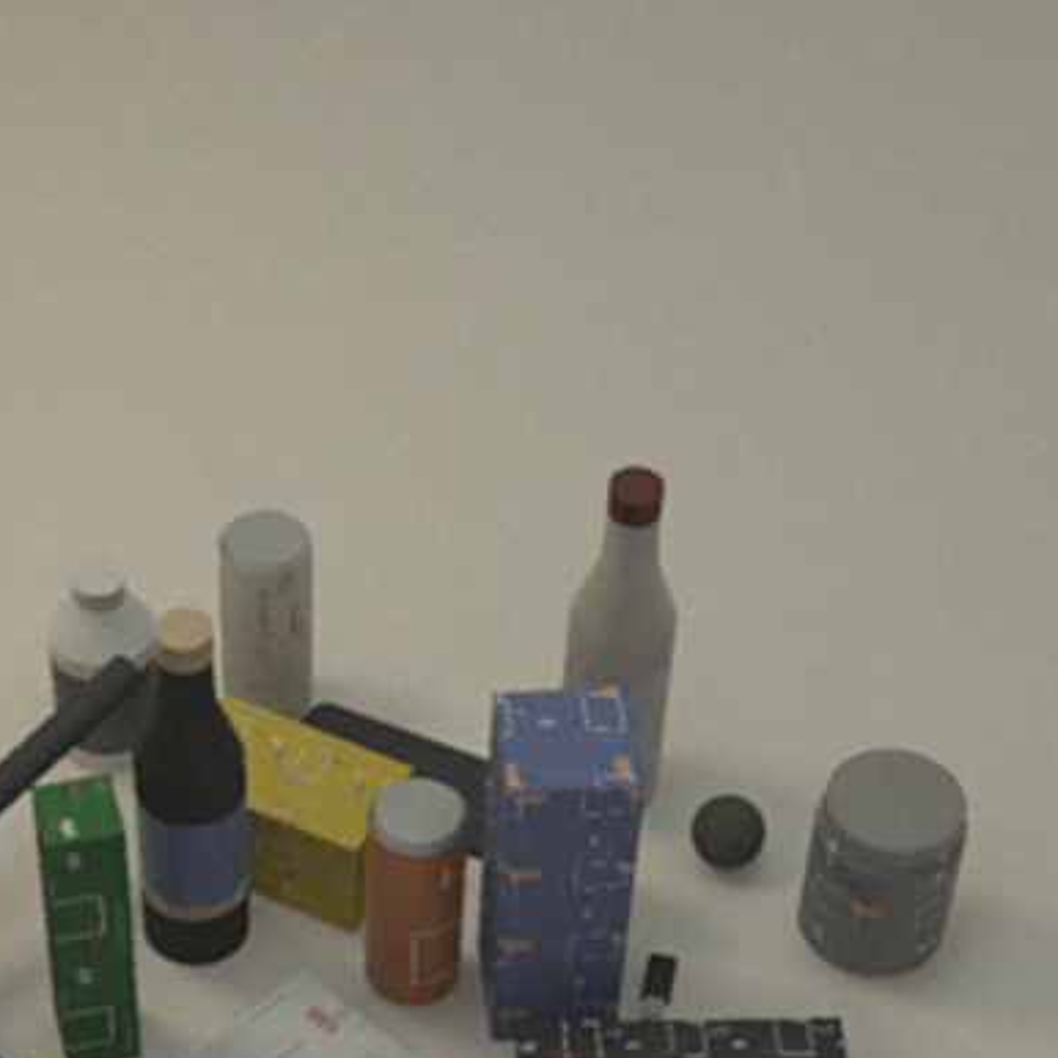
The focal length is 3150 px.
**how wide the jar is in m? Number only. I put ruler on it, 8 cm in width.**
0.08

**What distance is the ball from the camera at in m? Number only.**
1.79

